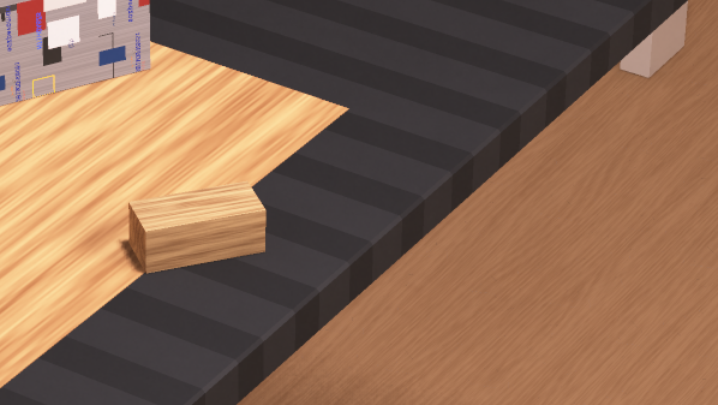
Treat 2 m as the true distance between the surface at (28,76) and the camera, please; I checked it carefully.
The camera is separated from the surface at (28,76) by 2 m.
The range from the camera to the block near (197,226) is 1.85 m.
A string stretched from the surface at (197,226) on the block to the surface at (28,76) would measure 0.2 m.
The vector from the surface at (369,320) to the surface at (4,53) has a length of 1.4 m.
